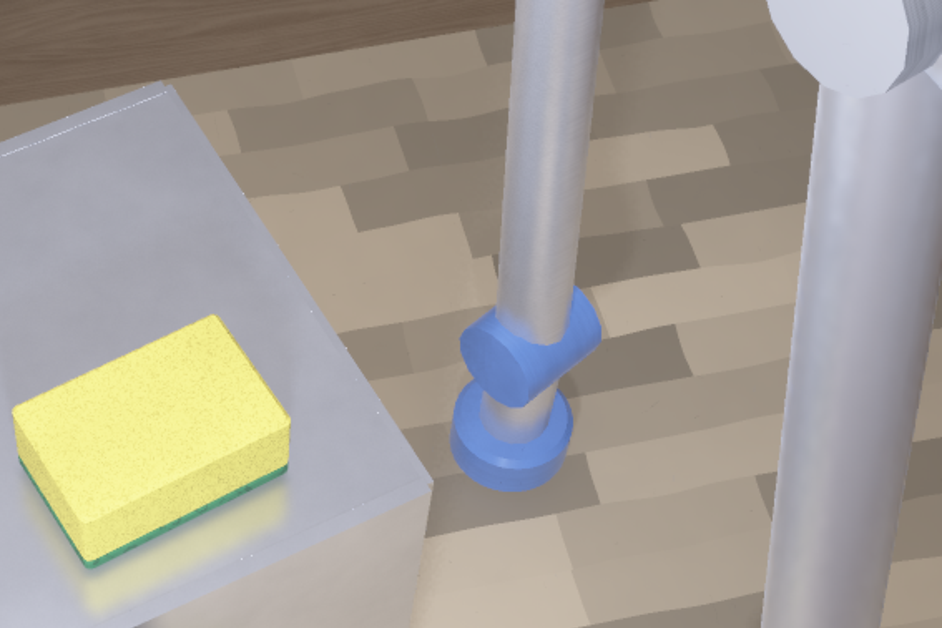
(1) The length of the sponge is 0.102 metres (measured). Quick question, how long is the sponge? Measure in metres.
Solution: 0.102
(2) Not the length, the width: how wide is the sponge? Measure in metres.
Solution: 0.073
